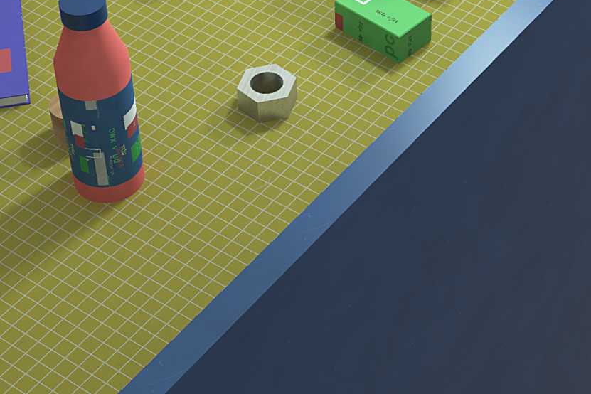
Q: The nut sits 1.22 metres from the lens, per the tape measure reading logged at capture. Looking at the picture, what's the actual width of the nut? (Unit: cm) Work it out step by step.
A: Depth ≈ 122.0 cm (as stated)
Edges: (238, 95), (297, 91)
Apparent size = sqrt((297 - 238)^2 + (95 - 91)^2) = 59 px
Focal length ≈ 1600 px
True size = depth * apparent size / focal length = 122.0 * 59 / 1600 = 4.5 cm
